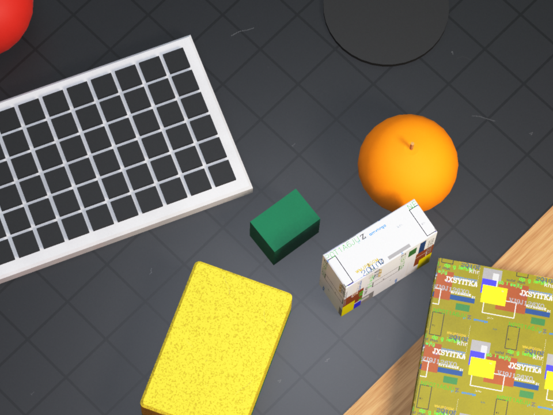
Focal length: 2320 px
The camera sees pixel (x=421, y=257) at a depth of 5 ft.
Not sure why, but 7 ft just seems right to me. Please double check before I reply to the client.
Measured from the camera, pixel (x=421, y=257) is 5 ft away.
